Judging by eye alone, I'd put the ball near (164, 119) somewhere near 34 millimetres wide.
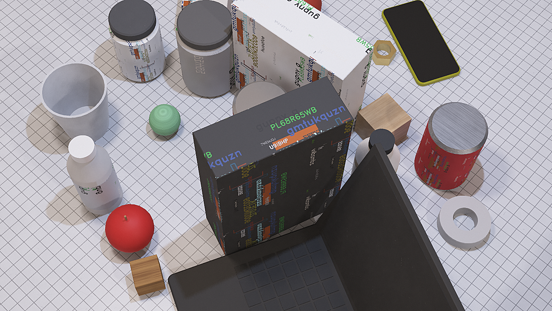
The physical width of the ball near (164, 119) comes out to 42 millimetres.
